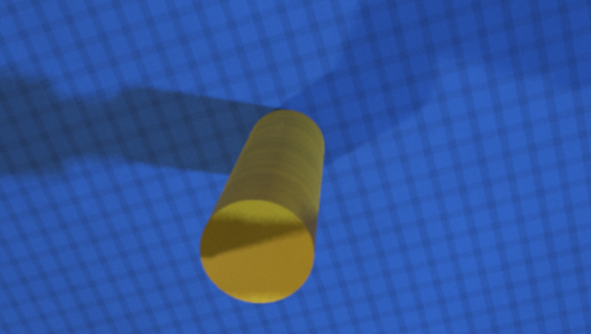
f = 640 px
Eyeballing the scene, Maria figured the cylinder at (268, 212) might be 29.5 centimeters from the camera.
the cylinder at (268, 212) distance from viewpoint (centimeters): 15.2
